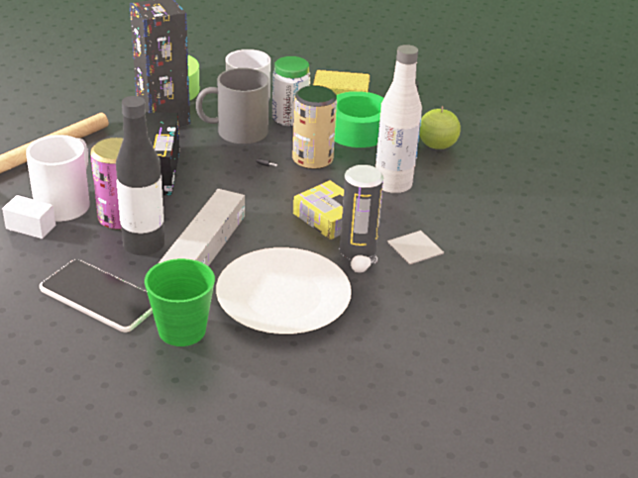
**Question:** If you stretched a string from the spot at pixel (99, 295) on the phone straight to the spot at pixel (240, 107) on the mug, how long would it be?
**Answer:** About 0.45 meters.

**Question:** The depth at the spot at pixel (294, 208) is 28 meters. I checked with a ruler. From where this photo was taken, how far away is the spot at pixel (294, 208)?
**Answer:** I think there's been a mix-up: it looks like 1.49 meters, not 28 meters.

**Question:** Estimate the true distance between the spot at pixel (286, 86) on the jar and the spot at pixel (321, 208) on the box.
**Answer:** About 0.3 meters.

